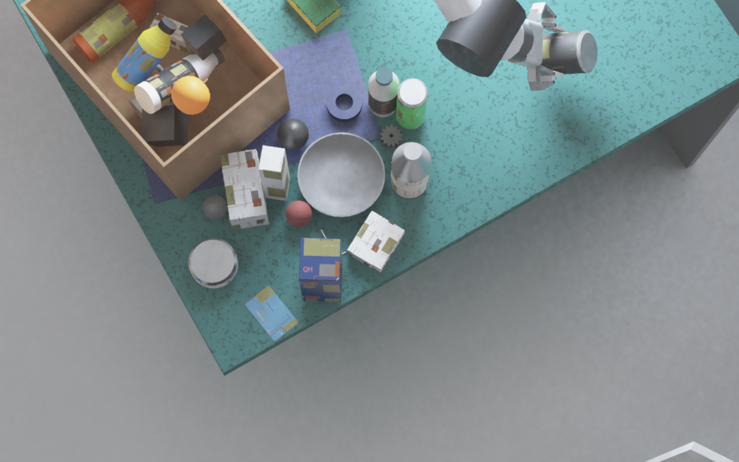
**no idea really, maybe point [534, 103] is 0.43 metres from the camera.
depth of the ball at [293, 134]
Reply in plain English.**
Measured from the camera, the ball at [293, 134] is 2.58 metres away.

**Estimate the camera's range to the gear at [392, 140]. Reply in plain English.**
Relative to the camera, the gear at [392, 140] sits at a depth of 2.61 metres.

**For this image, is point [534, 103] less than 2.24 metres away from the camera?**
No.

